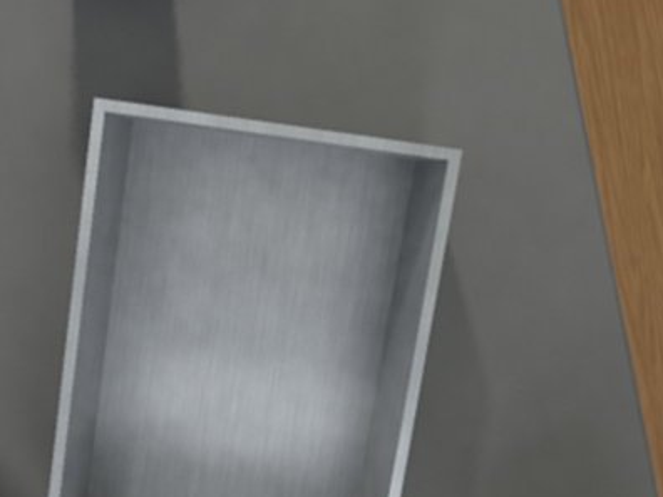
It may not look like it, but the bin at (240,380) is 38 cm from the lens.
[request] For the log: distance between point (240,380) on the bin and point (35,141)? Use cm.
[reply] Approx. 13 cm
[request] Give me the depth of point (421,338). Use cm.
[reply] Approx. 31 cm
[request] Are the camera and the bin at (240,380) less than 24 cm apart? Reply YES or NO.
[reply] NO
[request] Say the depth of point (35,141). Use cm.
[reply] Approx. 37 cm
